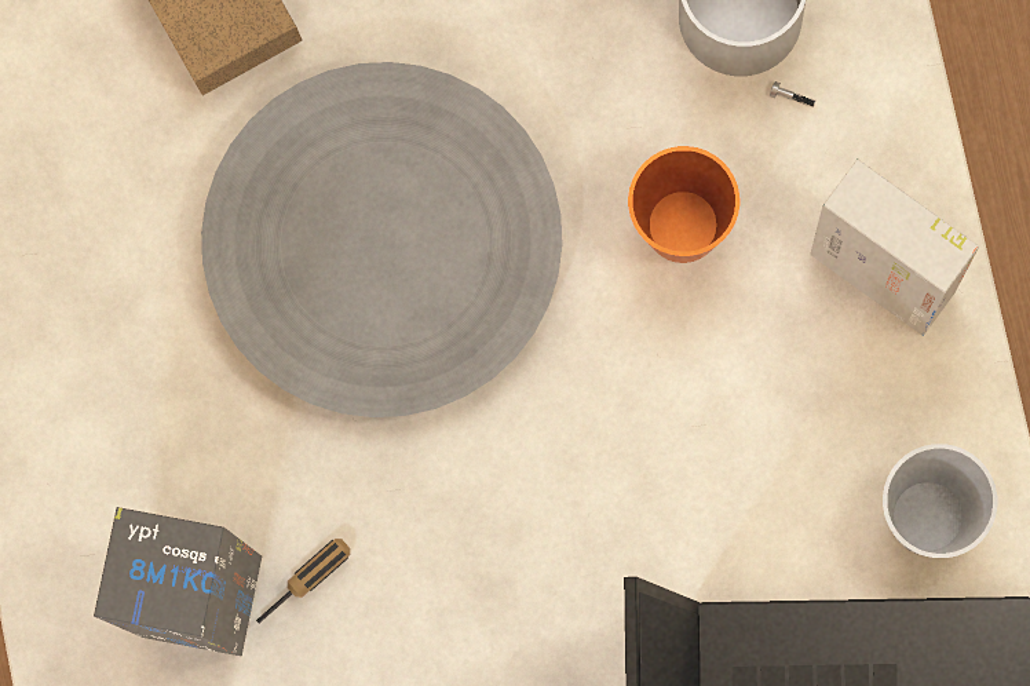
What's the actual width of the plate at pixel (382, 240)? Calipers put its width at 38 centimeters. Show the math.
Physical span ≈ 38.0 cm (from the question)
There's nothing to calculate: the width is 38.0 cm.
